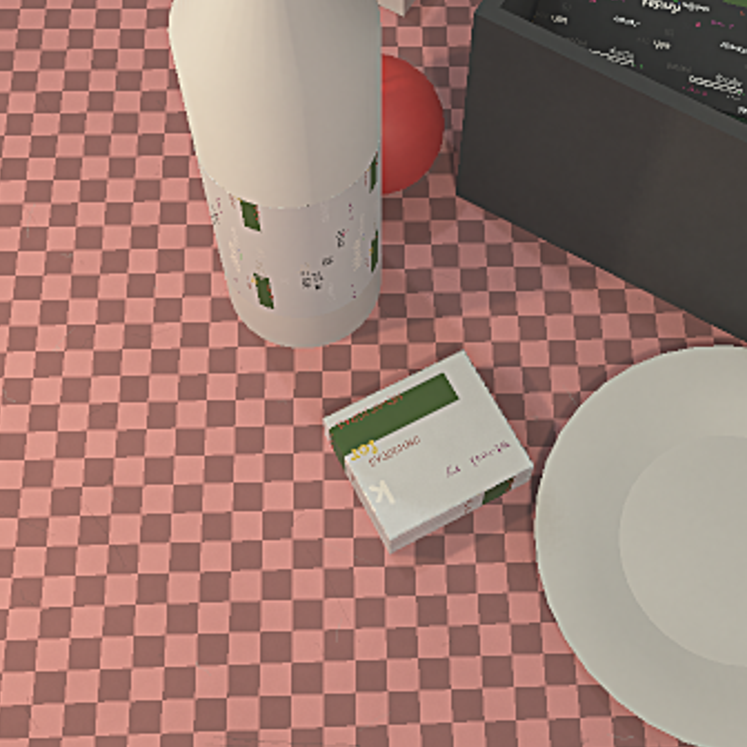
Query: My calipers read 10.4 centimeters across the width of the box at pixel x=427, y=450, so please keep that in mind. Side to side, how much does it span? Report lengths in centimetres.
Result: 10.4 centimeters
